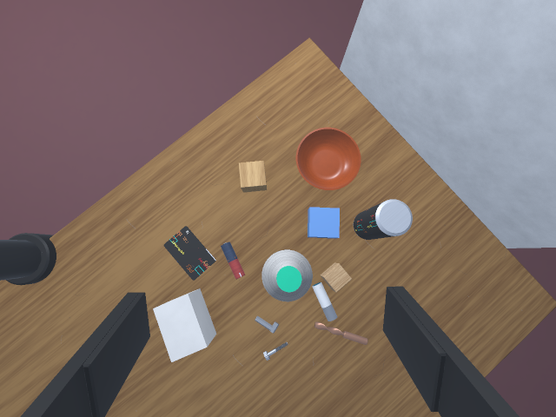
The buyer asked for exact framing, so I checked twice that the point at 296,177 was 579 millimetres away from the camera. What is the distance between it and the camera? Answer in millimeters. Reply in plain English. The camera is 579 millimetres from the point at 296,177.
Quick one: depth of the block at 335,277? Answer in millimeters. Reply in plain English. The depth is 513 millimetres.
